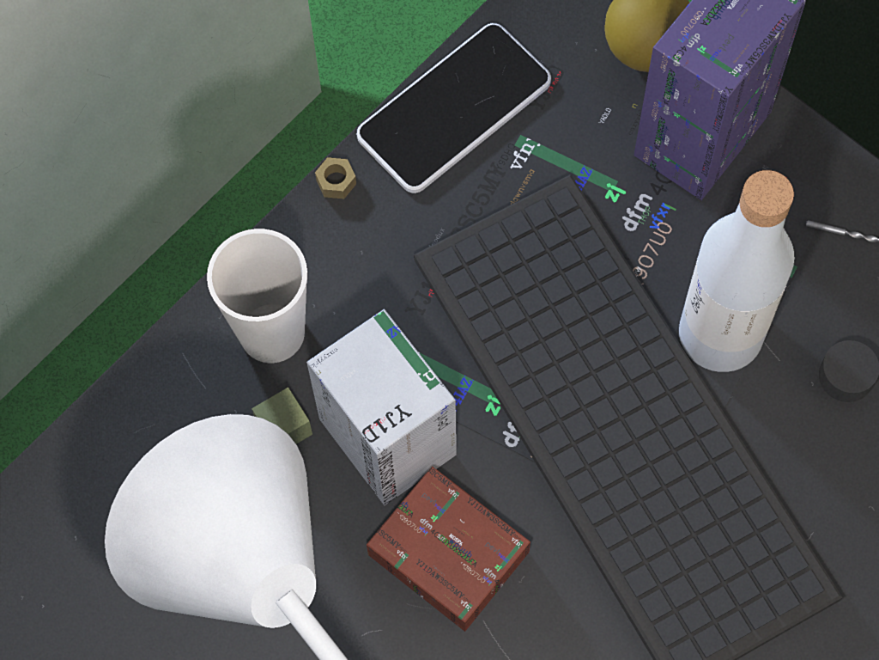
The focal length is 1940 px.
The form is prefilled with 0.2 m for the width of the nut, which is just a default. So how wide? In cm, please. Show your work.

Distance ≈ 141.0 cm
Edge pixels: (319, 185), (352, 170)
Size in pixels = √((352 − 319)² + (185 − 170)²) = 36 px
Physical size = distance × size in pixels / focal length = 141.0 × 36 / 1940 = 2.6 cm
